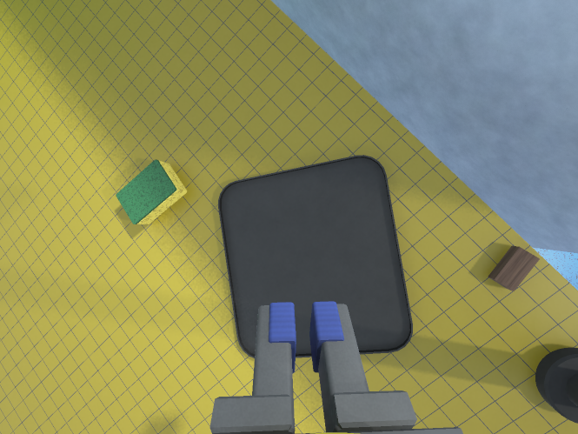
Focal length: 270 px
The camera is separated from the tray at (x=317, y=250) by 42.4 cm.
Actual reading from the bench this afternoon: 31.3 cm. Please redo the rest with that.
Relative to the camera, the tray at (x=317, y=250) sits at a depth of 31.3 cm.
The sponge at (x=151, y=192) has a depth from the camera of 33.6 cm.
